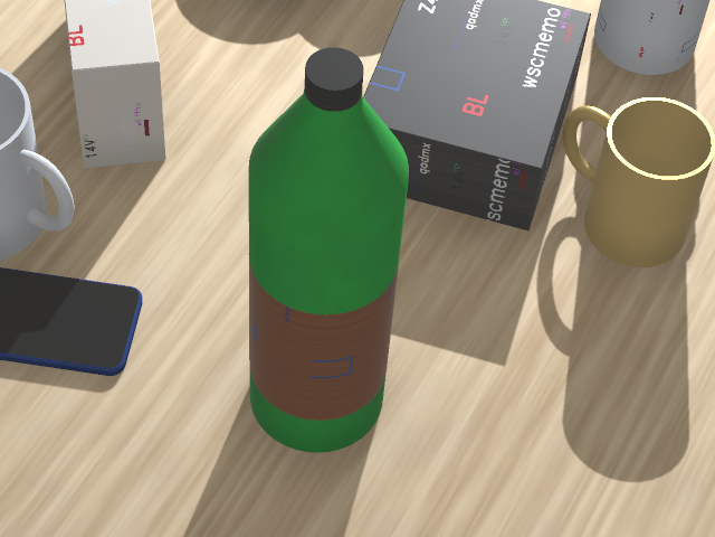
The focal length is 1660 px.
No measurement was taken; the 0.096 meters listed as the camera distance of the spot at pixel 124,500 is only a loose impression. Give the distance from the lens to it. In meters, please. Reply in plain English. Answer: It's 1.045 meters away.
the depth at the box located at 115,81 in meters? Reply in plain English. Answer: Around 1.136 meters.
